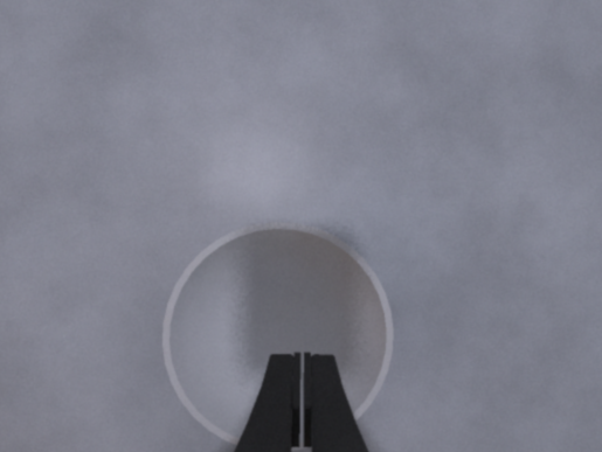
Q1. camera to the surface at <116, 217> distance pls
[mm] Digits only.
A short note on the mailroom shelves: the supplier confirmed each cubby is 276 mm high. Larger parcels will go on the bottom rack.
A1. 240

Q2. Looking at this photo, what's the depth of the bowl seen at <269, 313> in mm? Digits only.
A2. 241

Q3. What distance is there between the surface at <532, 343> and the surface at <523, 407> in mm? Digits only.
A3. 32

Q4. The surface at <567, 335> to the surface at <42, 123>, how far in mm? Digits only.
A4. 275

